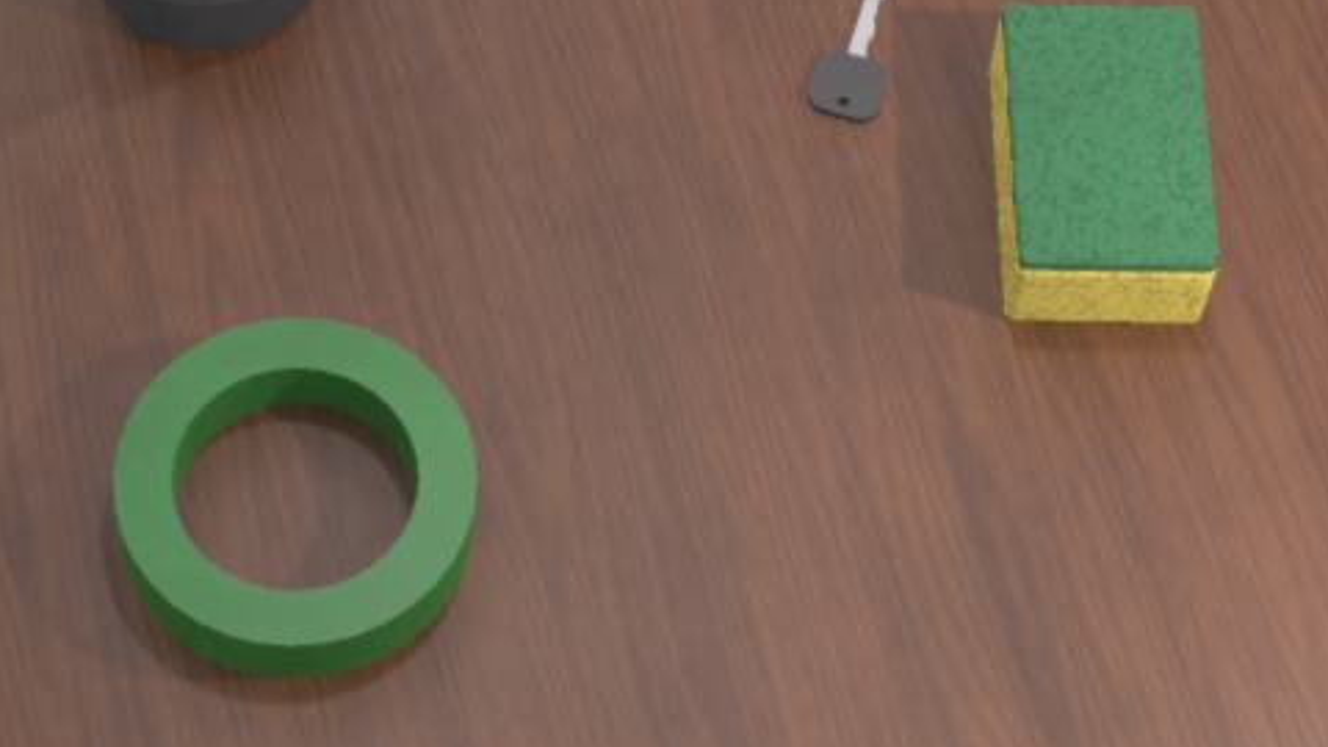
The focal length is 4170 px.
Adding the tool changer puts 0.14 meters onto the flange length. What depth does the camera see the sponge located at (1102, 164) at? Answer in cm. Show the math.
Physical size ≈ 10.3 cm
Opposite edges: (1094, 7), (1113, 319)
Size in pixels = sqrt((1113 - 1094)^2 + (319 - 7)^2) = 313 px
Depth = focal length * physical size / size in pixels = 4170 * 10.3 / 313 = 137.2 cm
